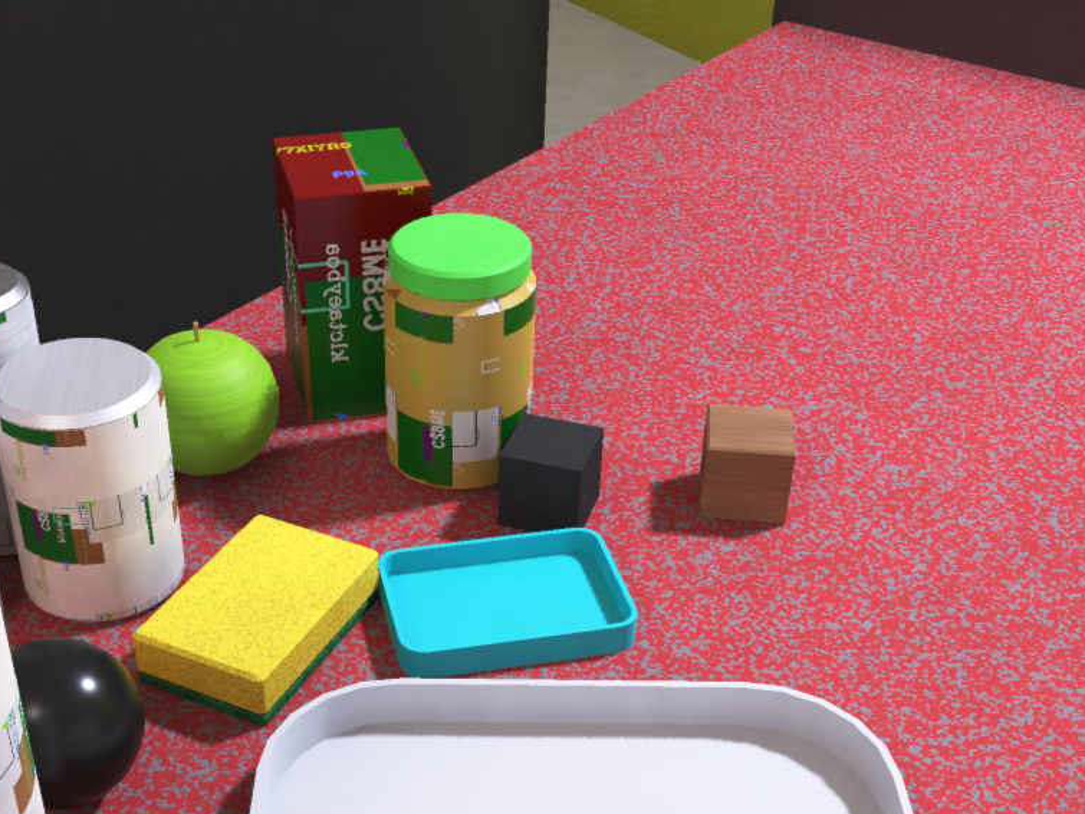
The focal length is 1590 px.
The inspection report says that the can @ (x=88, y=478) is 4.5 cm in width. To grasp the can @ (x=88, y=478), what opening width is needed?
4.5 cm.
